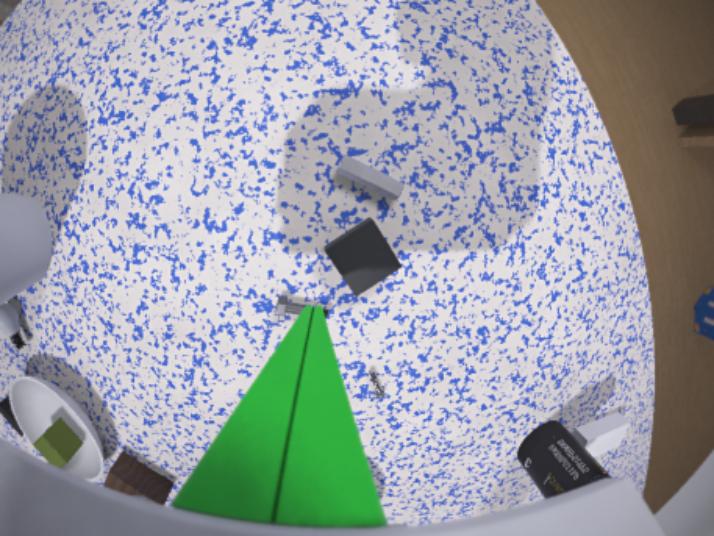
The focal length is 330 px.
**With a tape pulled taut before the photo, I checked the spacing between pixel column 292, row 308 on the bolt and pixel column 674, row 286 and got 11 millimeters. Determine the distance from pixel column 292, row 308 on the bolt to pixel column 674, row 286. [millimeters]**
That 11 millimeters doesn't fit this picture. I'd estimate 1927 millimeters.

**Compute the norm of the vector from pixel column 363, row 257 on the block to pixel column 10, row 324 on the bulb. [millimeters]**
254 millimeters

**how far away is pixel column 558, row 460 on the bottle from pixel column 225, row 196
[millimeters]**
272 millimeters

